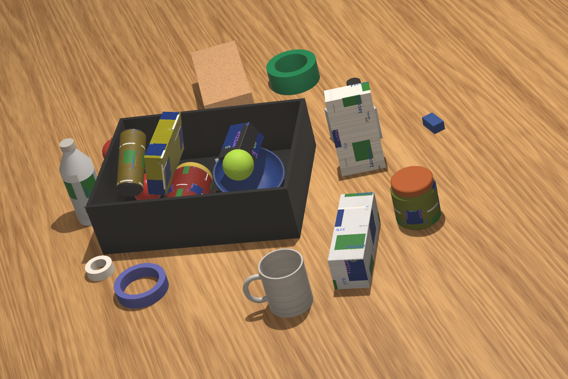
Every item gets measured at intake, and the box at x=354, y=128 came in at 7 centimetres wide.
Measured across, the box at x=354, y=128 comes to 7 centimetres.
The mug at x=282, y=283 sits 174 centimetres from the camera.
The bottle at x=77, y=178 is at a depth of 199 centimetres.
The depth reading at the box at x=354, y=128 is 196 centimetres.
